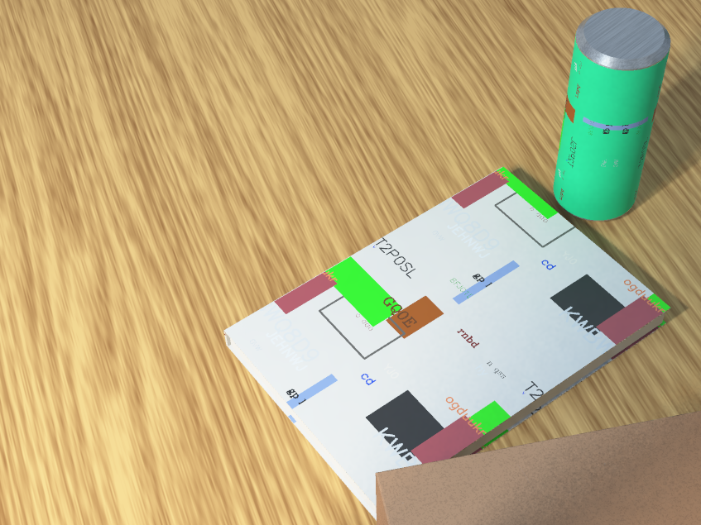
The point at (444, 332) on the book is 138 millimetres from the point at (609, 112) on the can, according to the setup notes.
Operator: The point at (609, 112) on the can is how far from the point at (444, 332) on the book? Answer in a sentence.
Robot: The point at (444, 332) on the book and the point at (609, 112) on the can are 138 millimetres apart.
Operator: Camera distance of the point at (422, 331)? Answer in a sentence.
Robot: The distance between the lens and the point at (422, 331) is 617 millimetres.
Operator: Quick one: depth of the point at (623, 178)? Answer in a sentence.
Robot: The camera is separated from the point at (623, 178) by 651 millimetres.
